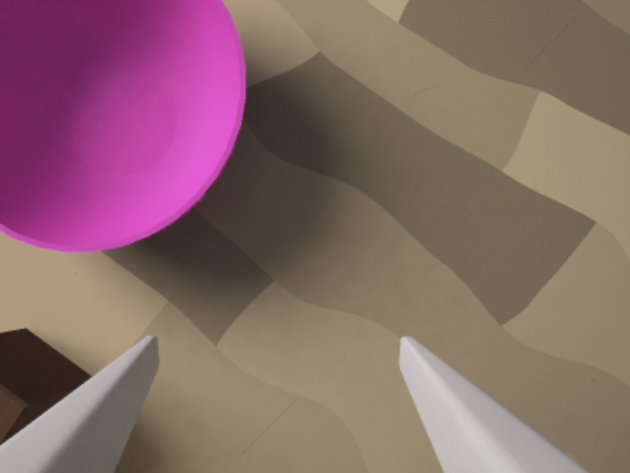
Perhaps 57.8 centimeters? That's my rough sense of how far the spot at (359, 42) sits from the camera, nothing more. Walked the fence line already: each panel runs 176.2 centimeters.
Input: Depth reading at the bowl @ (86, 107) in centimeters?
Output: 27.2 centimeters
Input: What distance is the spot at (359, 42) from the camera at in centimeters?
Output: 28.1 centimeters
